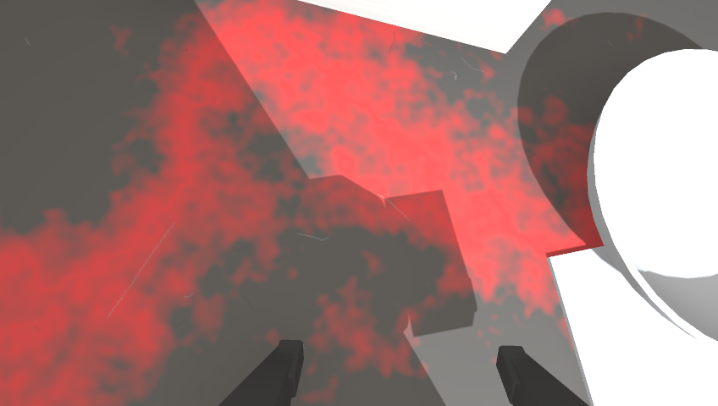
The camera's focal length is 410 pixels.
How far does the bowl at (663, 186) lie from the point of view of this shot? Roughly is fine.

Roughly 19cm

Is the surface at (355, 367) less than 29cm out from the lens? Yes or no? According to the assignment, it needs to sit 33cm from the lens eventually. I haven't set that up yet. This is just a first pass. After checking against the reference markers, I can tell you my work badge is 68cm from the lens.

Yes

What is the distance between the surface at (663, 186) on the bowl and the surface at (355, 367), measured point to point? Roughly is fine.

Roughly 16cm

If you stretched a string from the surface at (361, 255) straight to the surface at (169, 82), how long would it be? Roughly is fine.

Roughly 11cm

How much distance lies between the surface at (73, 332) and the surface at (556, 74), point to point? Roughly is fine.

Roughly 23cm

